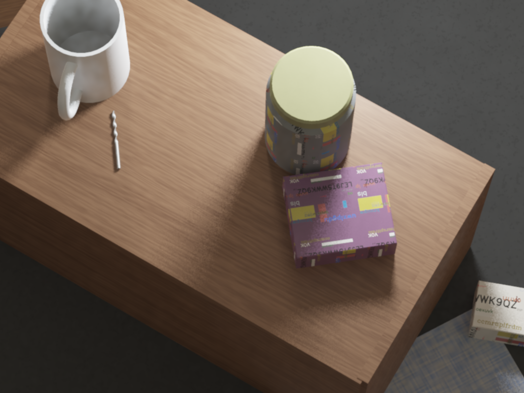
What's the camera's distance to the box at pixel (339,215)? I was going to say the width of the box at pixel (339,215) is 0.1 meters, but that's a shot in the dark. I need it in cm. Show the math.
True span ~ 8.7 cm
Opposite edges: (288, 222), (390, 207)
Span in the image = sqrt((390 - 288)**2 + (222 - 207)**2) = 103 px
Focal length ~ 2140 px
Distance from the camera = focal length * true span / span in the image = 2140 * 8.7 / 103 = 180.8 cm
